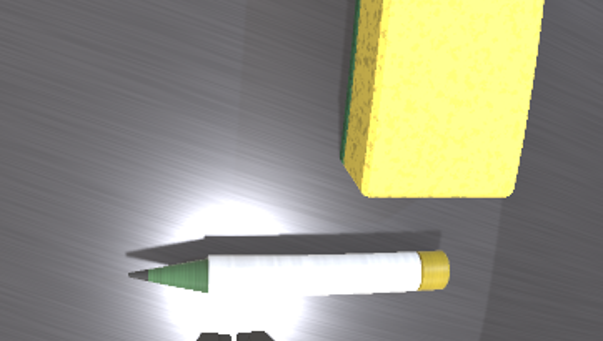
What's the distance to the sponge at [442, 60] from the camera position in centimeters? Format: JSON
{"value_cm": 22.5}

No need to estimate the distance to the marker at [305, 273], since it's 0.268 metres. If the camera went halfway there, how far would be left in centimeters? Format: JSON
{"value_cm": 13.4}

